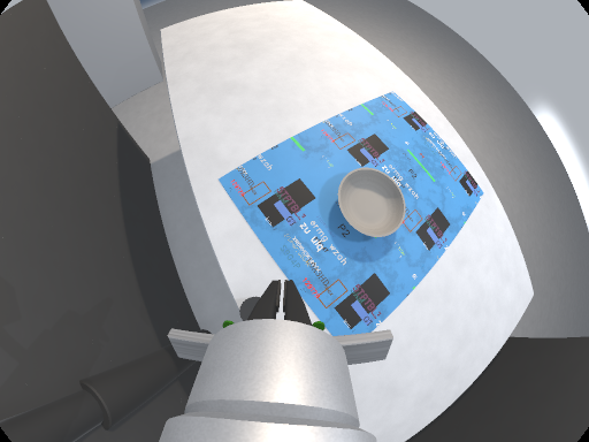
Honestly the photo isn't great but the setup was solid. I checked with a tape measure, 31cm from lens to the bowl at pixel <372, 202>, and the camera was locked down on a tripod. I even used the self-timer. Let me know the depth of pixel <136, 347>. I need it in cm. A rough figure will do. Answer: ~37cm
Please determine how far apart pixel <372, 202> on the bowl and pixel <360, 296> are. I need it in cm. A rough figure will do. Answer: ~13cm
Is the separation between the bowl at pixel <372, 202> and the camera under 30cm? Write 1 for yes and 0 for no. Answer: 0
